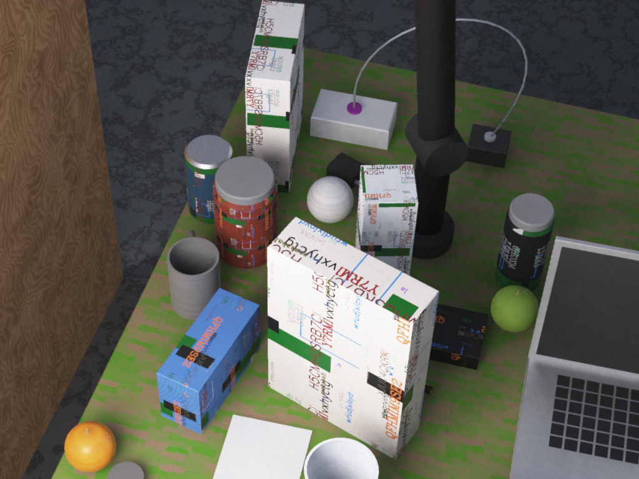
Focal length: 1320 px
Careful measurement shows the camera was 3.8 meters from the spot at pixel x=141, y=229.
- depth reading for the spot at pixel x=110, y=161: 3.97 meters.
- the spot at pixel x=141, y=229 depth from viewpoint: 3.8 meters.
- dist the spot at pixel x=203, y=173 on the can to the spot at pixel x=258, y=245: 0.16 meters.
